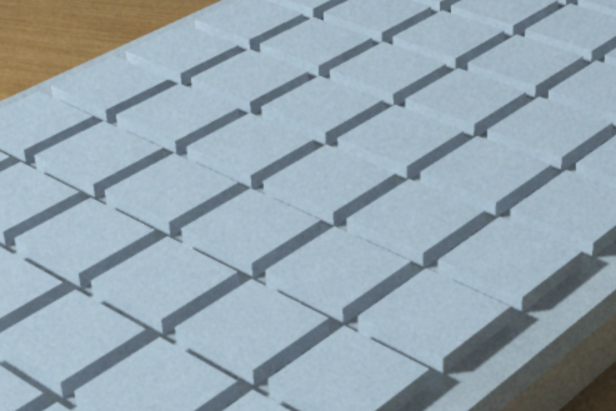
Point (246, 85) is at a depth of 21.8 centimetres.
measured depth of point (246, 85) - 21.8 centimetres.
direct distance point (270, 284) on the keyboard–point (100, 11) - 11.5 centimetres.
